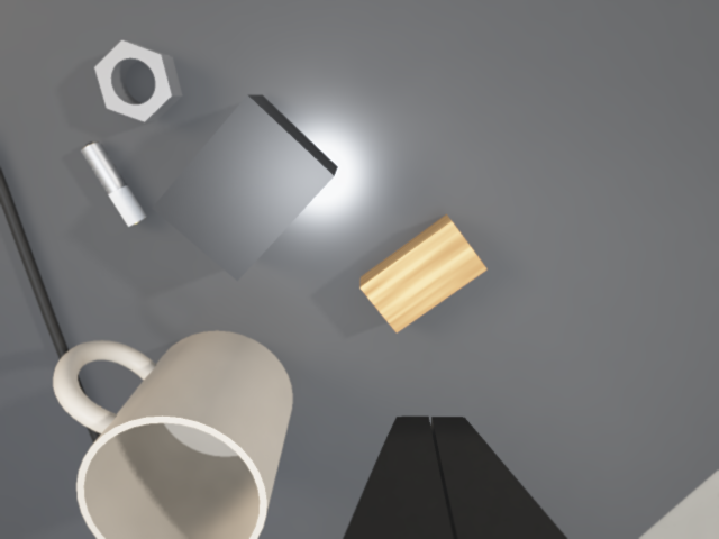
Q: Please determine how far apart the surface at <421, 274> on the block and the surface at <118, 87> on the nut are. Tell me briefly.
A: Approximately 17.4 centimeters.
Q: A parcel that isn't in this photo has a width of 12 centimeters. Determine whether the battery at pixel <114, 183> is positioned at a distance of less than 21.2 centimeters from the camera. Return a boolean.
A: false
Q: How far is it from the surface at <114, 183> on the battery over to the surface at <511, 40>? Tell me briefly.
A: About 20.9 centimeters, straight-line.
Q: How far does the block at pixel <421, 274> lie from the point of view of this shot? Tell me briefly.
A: Looks like 29.2 centimeters.
